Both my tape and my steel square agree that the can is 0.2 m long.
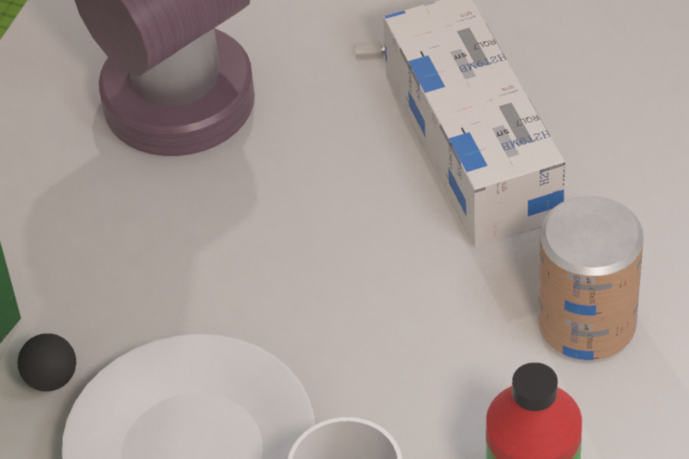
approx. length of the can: 0.2 m
